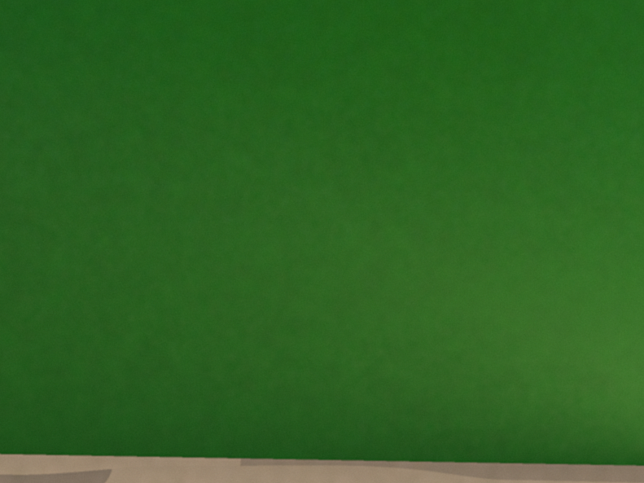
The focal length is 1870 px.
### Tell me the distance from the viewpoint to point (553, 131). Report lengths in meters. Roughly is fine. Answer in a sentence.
Point (553, 131) sits about 0.44 m away.

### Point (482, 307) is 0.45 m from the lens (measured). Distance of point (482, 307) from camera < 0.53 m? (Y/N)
Y

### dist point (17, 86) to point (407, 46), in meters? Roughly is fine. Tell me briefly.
0.09 m

